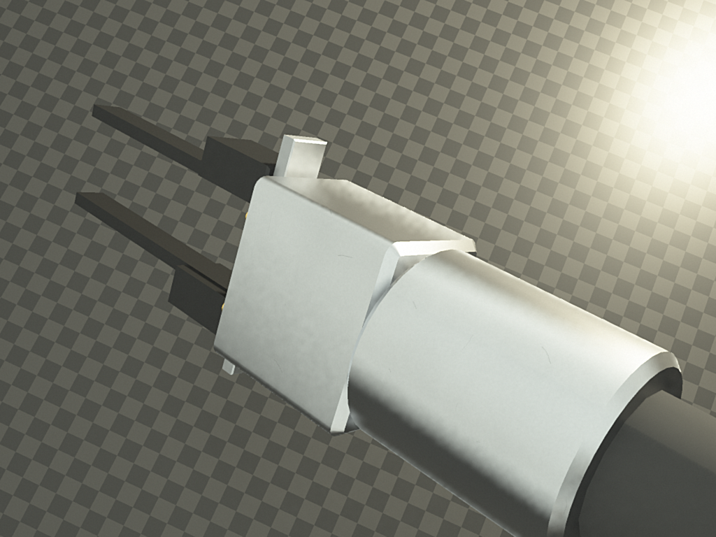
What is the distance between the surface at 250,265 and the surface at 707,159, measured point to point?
0.443 m
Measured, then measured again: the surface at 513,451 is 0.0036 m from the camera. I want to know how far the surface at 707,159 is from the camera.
0.621 m
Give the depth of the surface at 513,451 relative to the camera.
0.0036 m can't be right. It looks like about 0.219 m.
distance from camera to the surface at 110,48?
0.645 m
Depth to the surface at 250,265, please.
0.288 m
